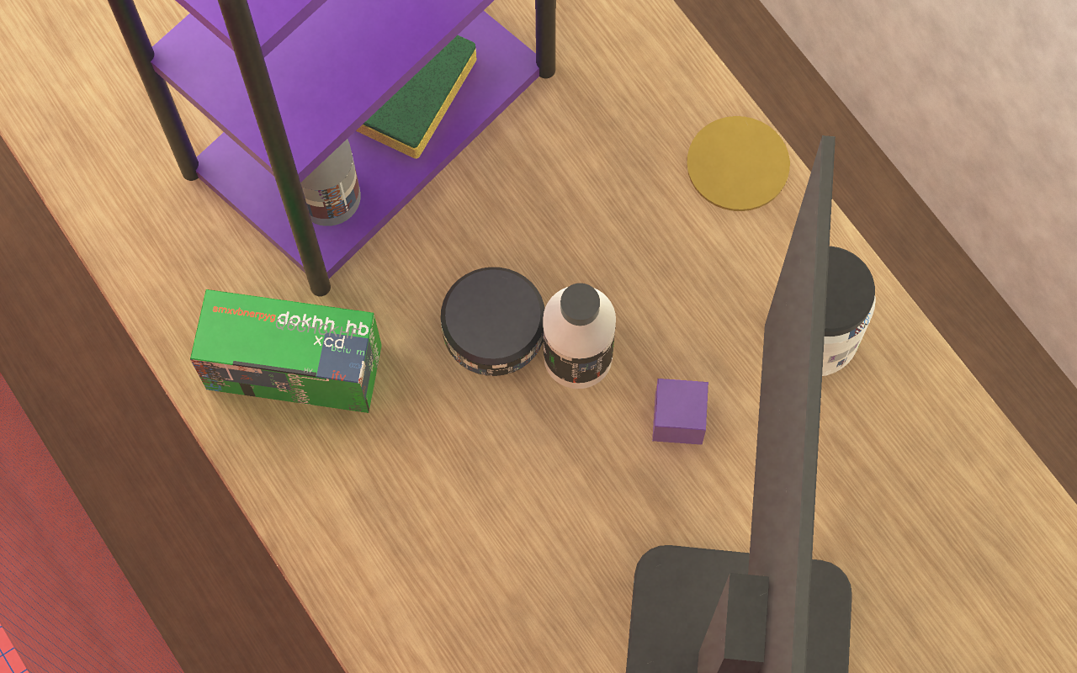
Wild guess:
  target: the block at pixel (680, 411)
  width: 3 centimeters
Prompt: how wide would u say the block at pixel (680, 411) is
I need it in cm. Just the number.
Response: 4

